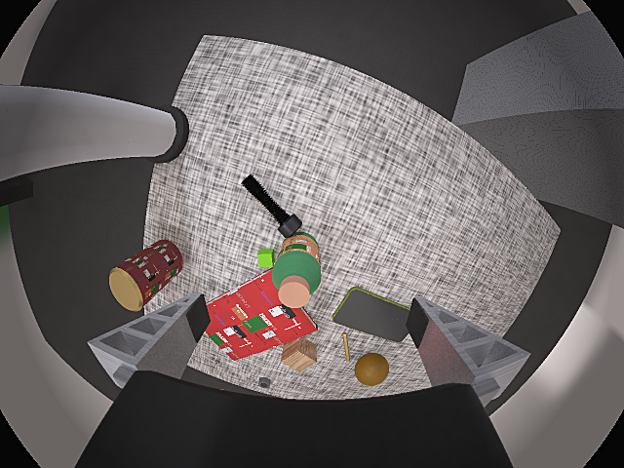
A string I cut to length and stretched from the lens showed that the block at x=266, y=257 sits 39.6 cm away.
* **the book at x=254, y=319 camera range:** 44.9 cm
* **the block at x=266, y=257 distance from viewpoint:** 39.6 cm
